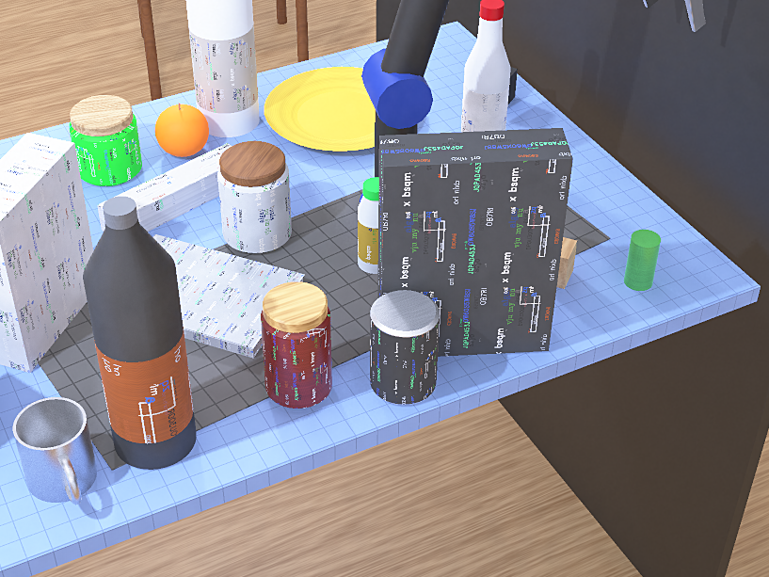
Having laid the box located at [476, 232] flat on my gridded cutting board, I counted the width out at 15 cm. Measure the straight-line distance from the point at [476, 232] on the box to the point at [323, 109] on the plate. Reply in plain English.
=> Going straight from the point at [476, 232] on the box to the point at [323, 109] on the plate covers 44 cm.
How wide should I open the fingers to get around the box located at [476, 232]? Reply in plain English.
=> Width-wise, the box located at [476, 232] comes in at 15 cm.
